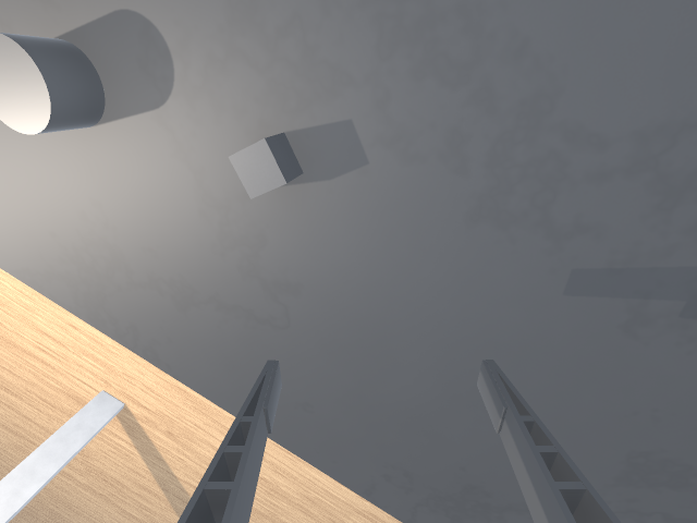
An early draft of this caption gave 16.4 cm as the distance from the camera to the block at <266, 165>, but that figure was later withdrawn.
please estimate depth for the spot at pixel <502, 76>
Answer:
12.6 cm.
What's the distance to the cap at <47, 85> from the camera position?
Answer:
14.3 cm.
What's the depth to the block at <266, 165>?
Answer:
14.3 cm.
